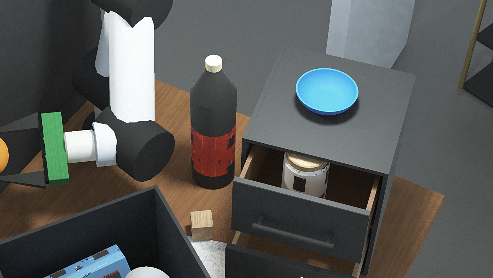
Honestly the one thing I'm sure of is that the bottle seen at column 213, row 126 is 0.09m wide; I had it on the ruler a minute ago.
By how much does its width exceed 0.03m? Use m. 0.06
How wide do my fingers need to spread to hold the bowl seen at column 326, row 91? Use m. 0.11
